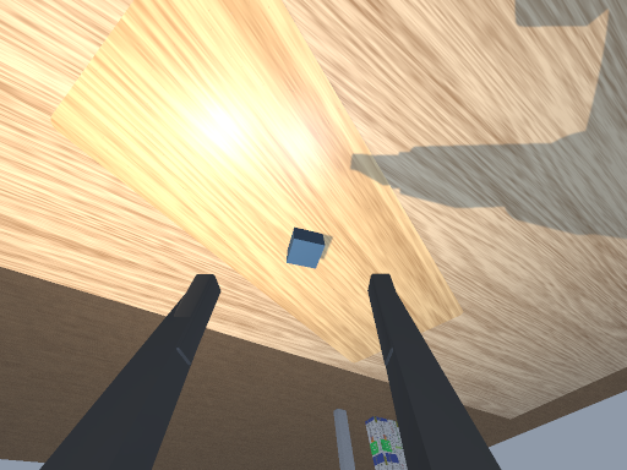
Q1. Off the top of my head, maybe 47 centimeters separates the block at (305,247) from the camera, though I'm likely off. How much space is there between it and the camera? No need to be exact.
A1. It's about 30 centimeters away.

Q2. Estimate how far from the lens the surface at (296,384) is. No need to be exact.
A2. 203 centimeters from the camera.

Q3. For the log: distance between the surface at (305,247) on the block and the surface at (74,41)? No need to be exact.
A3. About 30 centimeters, straight-line.

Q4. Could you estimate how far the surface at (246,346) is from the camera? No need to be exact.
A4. 169 centimeters, roughly.

